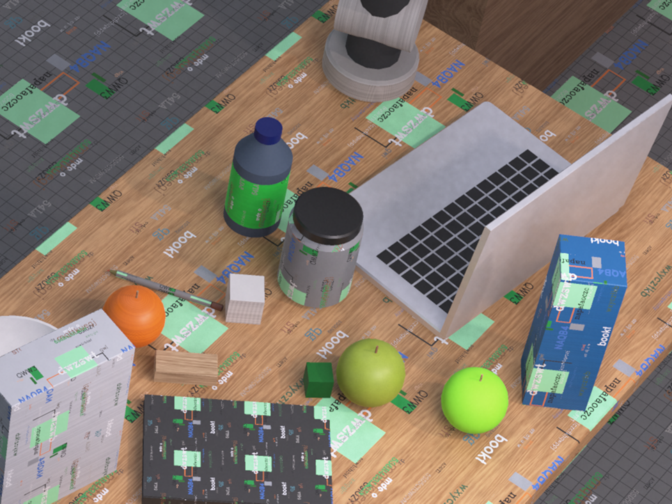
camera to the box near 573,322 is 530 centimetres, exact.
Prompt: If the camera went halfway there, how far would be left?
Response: 265 centimetres

